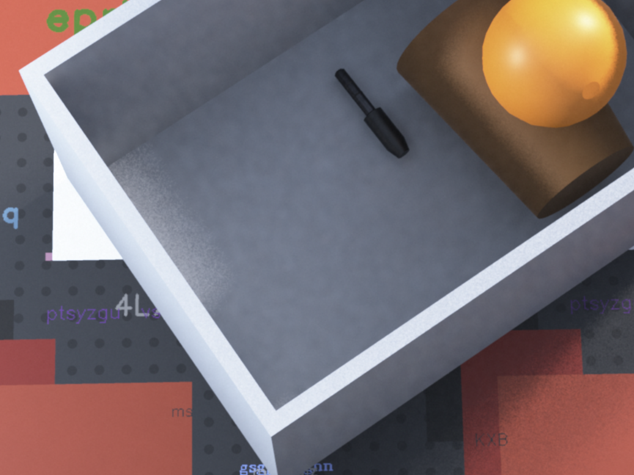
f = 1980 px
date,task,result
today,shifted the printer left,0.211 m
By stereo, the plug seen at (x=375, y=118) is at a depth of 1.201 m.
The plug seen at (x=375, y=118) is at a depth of 1.201 m.
